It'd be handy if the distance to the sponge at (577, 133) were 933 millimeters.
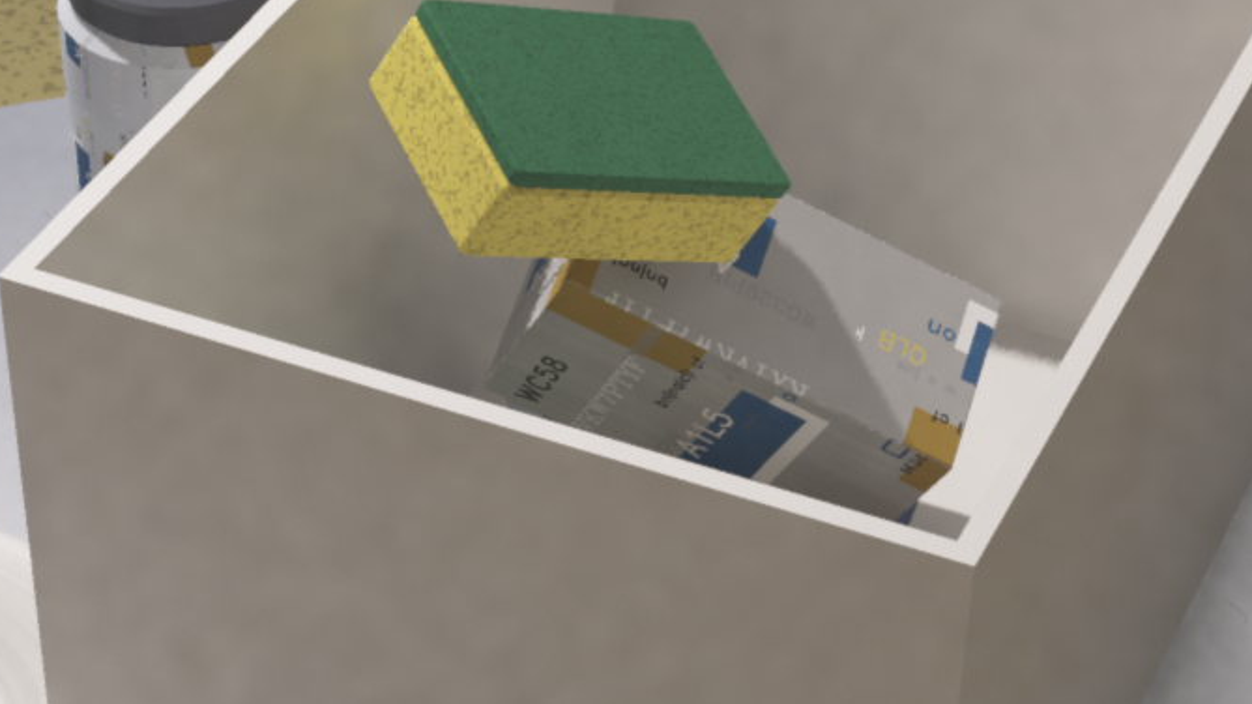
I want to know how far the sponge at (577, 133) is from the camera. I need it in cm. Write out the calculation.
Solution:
Real size ≈ 11.2 cm
Edge pixels: (390, 121), (774, 154)
Size in the image = √((774 - 390)² + (154 - 121)²) = 385 px
Focal length ≈ 3500 px
Distance = focal length × real size / size in the image = 3500 × 11.2 / 385 = 101.8 cm
